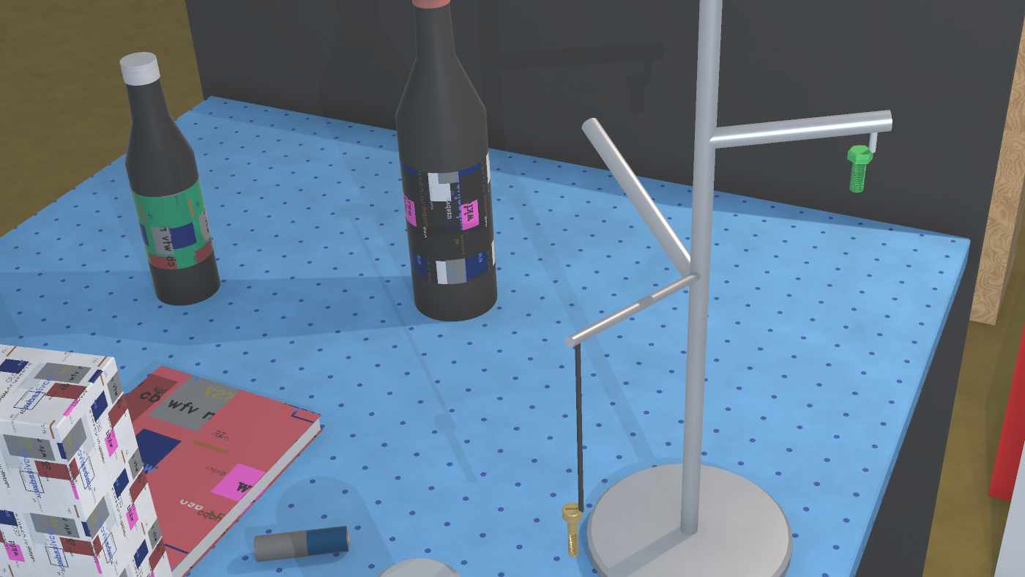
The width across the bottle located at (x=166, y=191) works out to 58 millimeters.
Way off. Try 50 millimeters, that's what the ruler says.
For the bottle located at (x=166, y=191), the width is 50 millimeters.
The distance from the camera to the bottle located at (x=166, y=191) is 979 millimeters.
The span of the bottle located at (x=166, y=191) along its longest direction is 203 millimeters.
